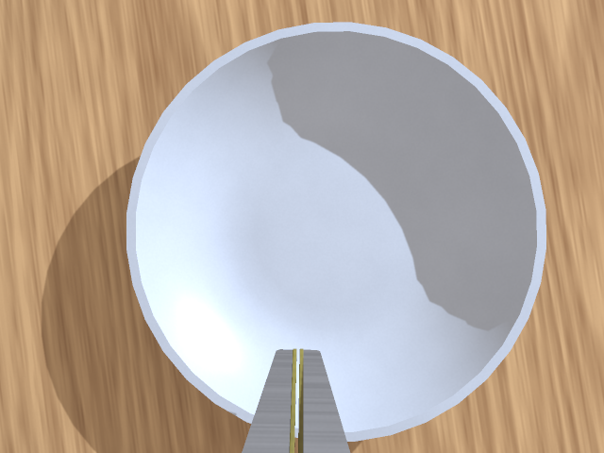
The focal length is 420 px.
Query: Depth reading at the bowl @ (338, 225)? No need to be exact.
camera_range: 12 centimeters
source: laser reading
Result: 12 centimeters
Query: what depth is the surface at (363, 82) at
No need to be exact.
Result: 11 centimeters
